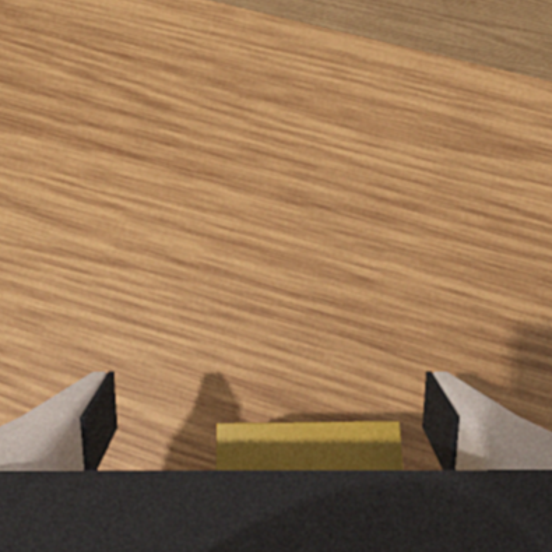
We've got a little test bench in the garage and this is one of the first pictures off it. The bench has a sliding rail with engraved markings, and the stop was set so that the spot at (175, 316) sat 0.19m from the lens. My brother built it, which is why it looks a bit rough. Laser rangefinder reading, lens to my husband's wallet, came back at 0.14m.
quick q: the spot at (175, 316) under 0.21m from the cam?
yes

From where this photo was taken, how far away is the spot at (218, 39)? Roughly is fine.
0.22m

